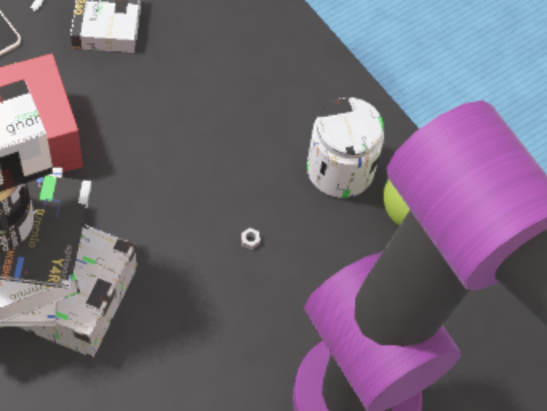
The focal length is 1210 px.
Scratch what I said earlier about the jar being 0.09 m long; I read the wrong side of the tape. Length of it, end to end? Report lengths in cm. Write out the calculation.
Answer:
Distance from the camera ≈ 136.5 cm
Opposite edges: (333, 195), (357, 99)
Span in the image = sqrt((357 - 333)^2 + (195 - 99)^2) = 99 px
True span = distance from the camera * span in the image / focal length = 136.5 * 99 / 1210 = 11.2 cm
